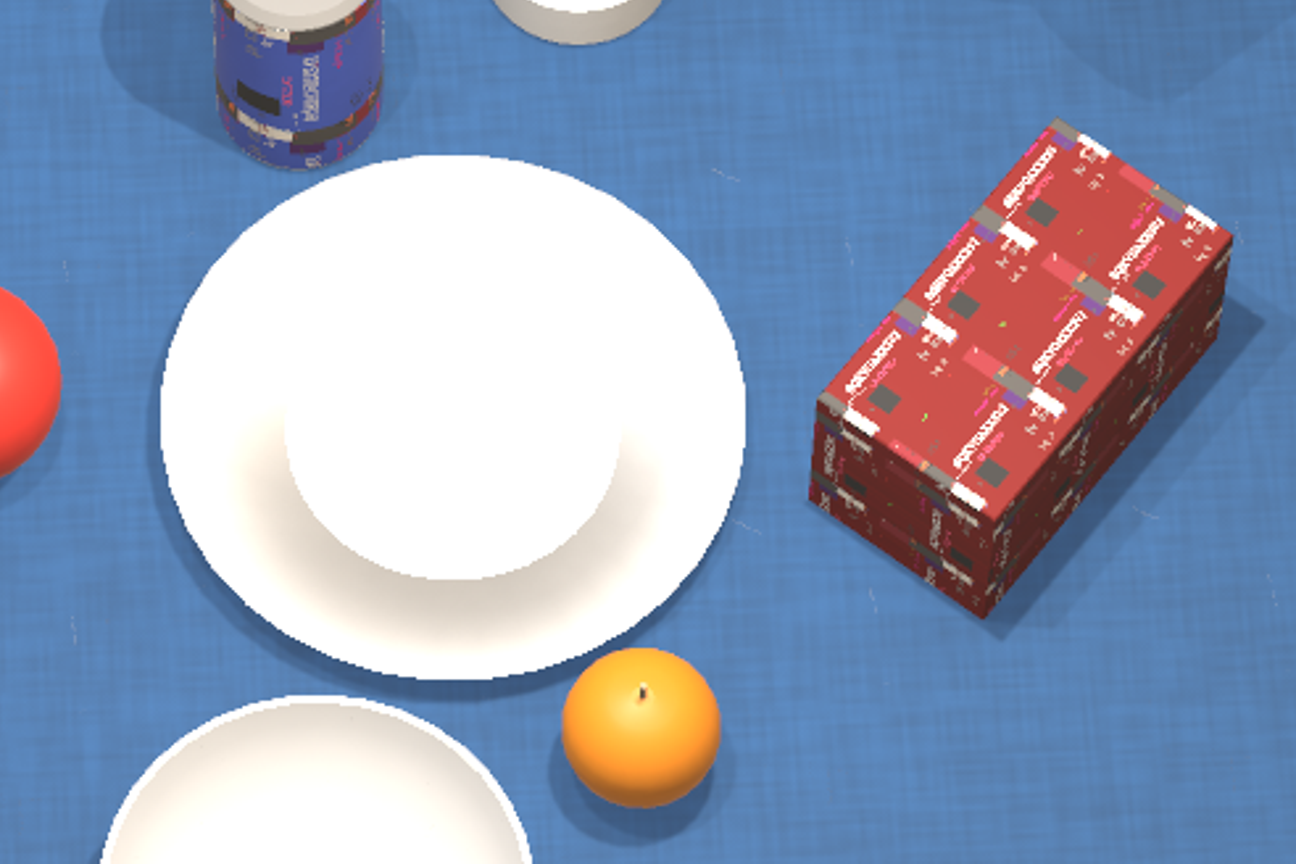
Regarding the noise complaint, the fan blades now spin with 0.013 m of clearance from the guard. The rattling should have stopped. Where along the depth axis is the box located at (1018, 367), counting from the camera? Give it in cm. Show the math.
Physical size ≈ 17.5 cm
Endpoints: (873, 541), (1163, 190)
Size in the image = sqrt((1163 - 873)^2 + (541 - 190)^2) = 455 px
Focal length ≈ 9240 px
Distance from the camera = focal length * physical size / size in the image = 9240 * 17.5 / 455 = 355.4 cm
